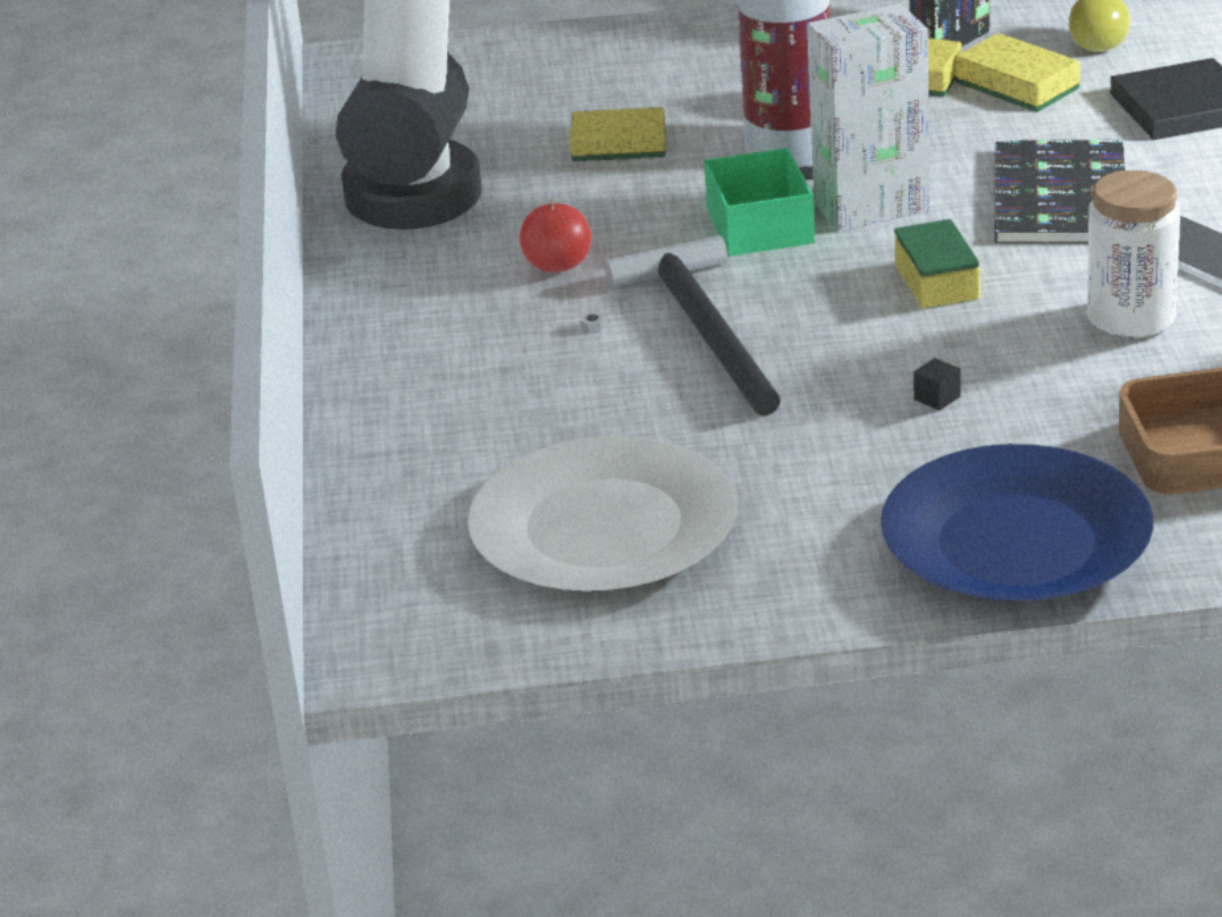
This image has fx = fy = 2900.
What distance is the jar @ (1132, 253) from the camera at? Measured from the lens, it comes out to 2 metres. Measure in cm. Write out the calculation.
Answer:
Distance from the camera ≈ 200.0 cm (given)
No estimate is needed, so the answer is 200.0 cm.
